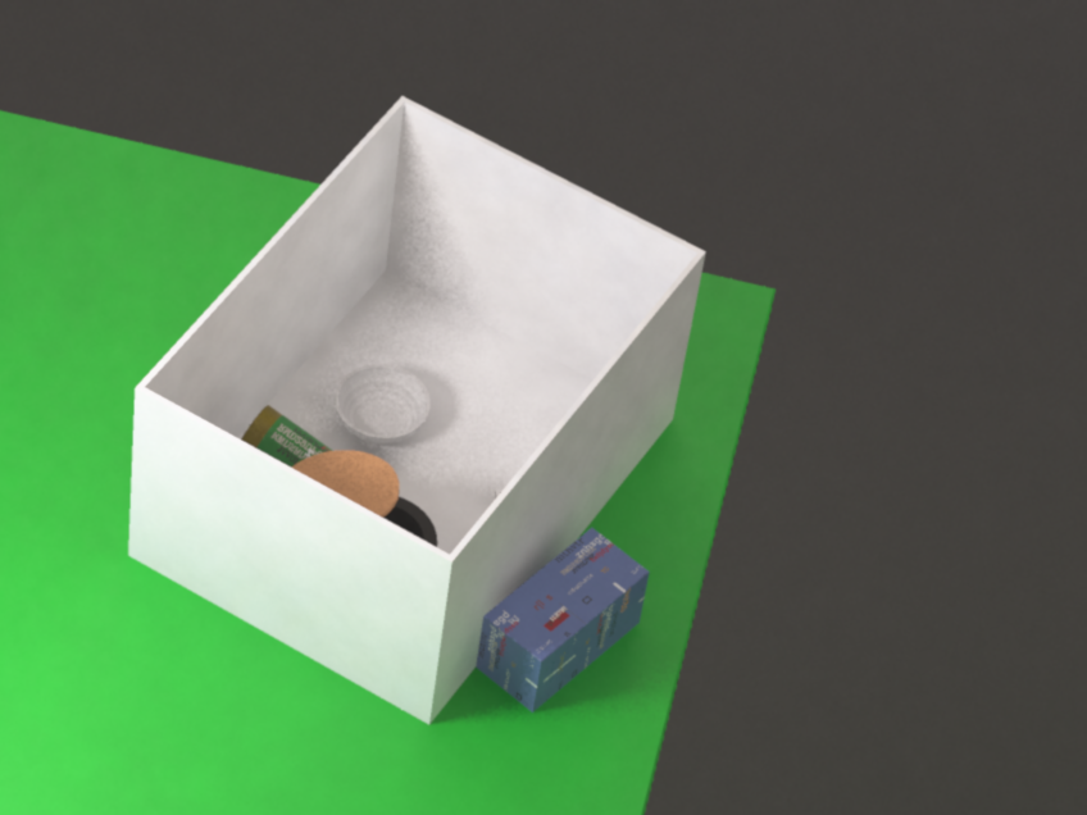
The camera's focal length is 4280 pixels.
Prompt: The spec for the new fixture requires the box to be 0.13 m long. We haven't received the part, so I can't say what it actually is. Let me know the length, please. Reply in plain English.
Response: 0.15 m end to end.

